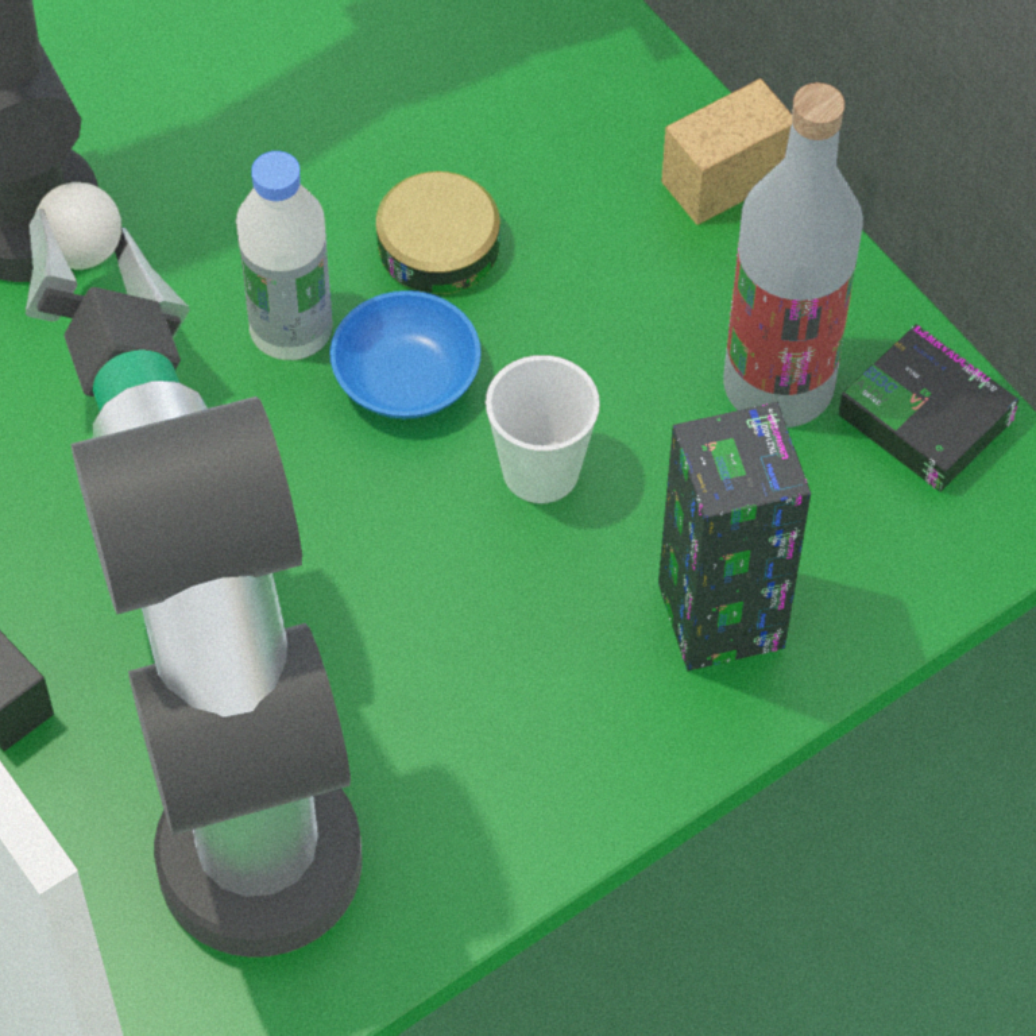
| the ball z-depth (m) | 2.02 |
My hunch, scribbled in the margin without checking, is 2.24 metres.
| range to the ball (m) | 2.02 |
